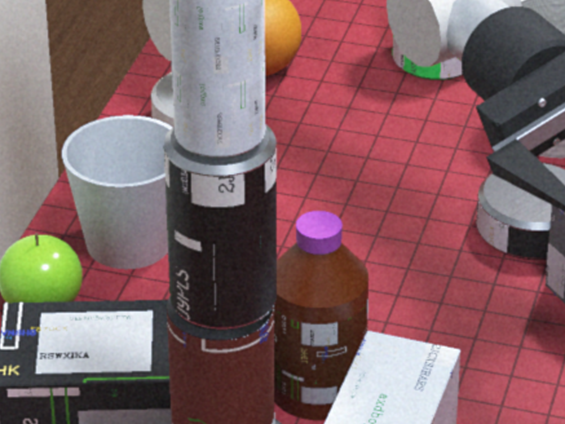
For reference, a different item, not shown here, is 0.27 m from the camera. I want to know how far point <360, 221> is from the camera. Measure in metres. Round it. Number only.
1.7
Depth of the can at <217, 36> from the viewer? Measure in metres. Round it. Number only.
1.2
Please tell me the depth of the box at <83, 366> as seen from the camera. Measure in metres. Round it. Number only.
1.5
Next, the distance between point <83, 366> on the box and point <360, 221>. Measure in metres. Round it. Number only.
0.3
